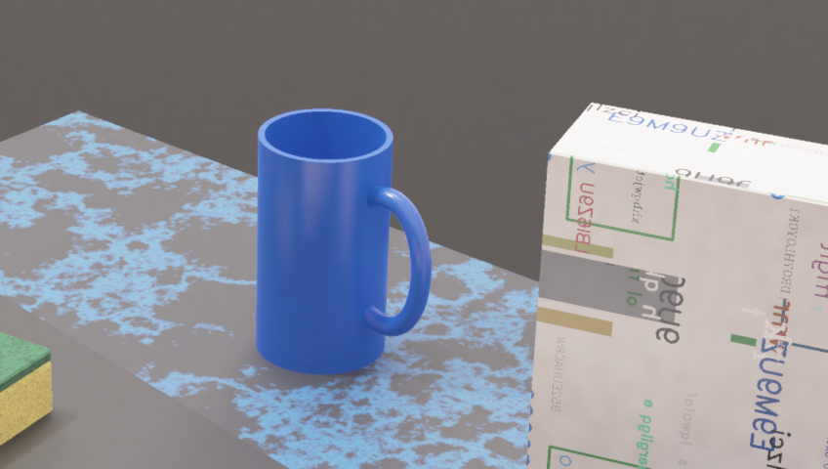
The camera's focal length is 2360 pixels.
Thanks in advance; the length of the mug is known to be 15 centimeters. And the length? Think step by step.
Actual size = 15.0 cm (from the question)
No estimate is needed, so the answer is 15.0 cm.
